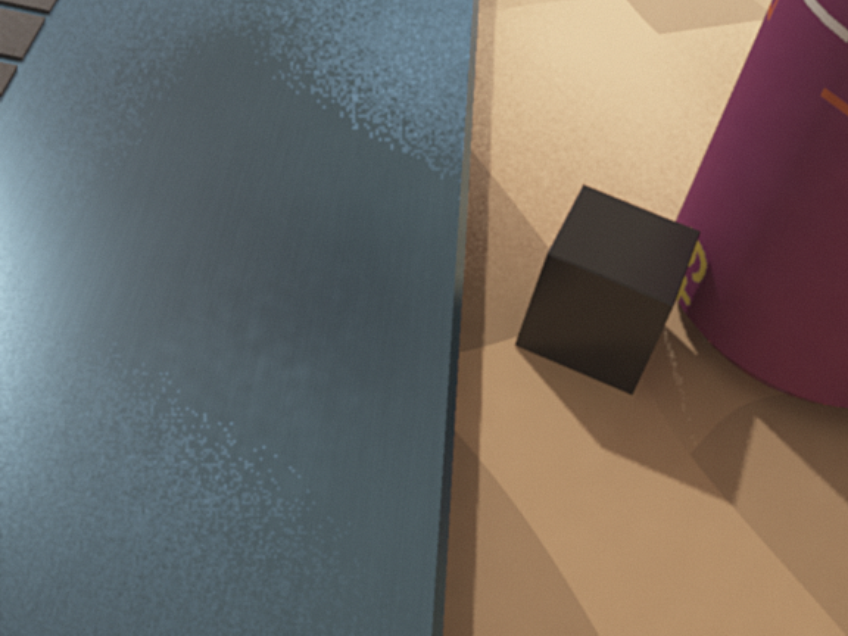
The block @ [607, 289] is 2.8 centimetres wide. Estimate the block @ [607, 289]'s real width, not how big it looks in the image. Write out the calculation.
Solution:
Real span = 2.8 cm, as given
There's nothing to calculate: the width is 2.8 cm.
